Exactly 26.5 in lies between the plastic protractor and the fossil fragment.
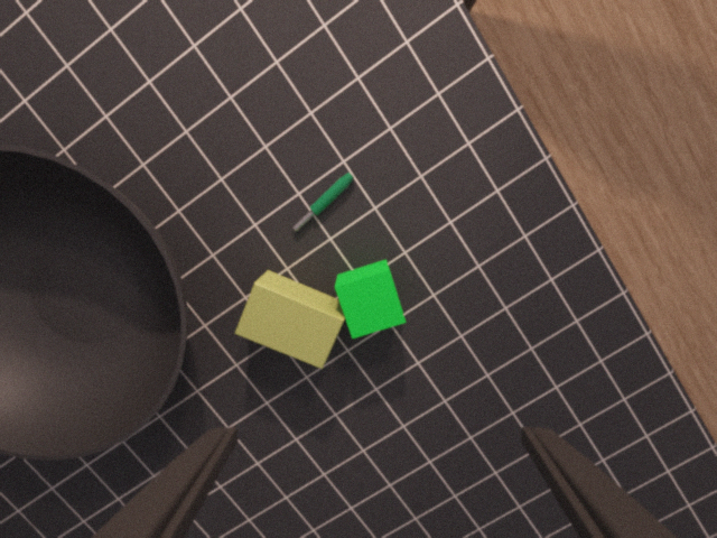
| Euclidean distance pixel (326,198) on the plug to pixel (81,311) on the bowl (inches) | 7.6 |
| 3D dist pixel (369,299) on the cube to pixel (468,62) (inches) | 6.4 |
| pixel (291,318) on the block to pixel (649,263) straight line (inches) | 46 |
